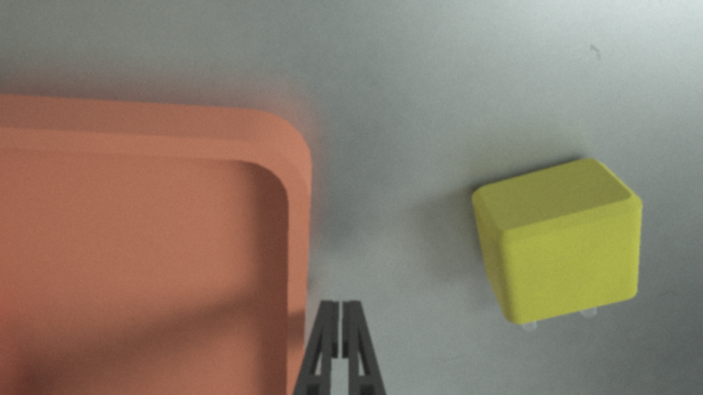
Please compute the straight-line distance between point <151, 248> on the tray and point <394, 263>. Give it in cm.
7.6 cm
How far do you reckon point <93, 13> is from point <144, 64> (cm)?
1.5 cm
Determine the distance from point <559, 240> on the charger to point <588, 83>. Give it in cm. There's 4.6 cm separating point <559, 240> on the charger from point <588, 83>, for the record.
4.6 cm
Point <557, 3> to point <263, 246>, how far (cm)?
11.2 cm
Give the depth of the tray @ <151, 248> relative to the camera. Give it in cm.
15.1 cm
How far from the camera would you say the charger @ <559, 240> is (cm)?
12.5 cm
